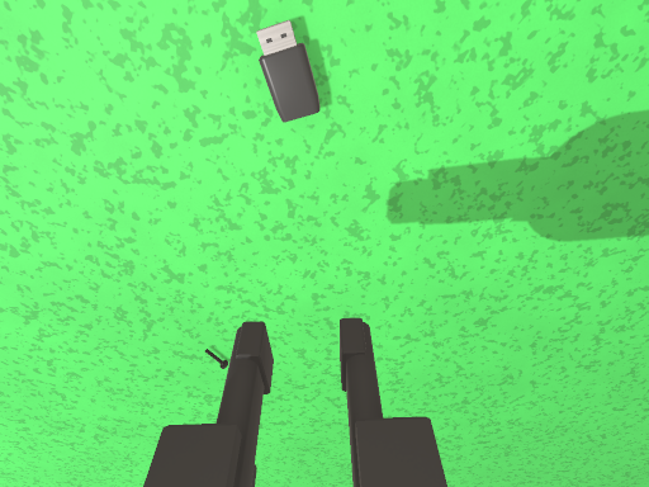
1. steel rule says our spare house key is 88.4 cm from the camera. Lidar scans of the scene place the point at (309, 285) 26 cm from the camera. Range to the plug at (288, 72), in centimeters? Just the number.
15.8
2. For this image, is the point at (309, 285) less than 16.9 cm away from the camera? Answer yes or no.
No
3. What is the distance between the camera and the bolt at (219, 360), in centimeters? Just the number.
31.2
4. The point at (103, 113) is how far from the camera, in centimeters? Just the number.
17.9
